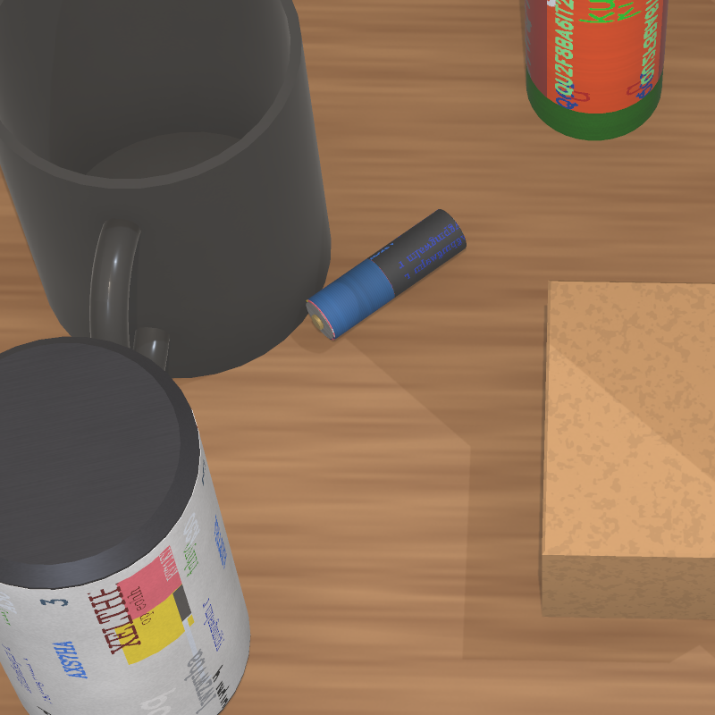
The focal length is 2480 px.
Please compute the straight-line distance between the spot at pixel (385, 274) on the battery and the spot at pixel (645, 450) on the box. 10.8 cm
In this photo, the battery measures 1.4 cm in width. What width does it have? 1.4 cm
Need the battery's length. 5.3 cm
